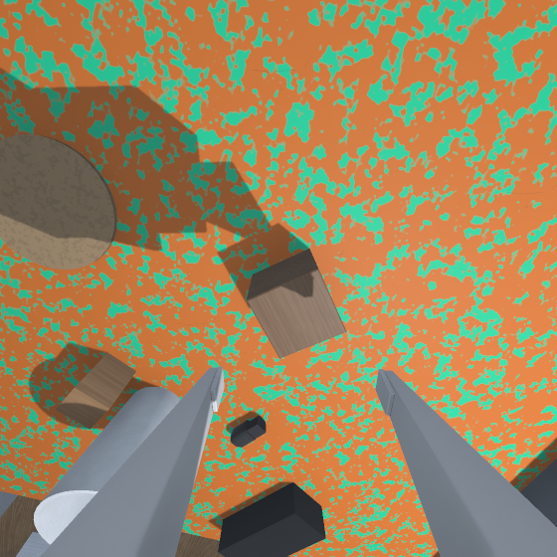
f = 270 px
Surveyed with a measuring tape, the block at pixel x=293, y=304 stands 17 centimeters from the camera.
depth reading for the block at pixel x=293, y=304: 17 centimeters
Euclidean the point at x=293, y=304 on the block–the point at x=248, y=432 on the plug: 15.8 centimeters
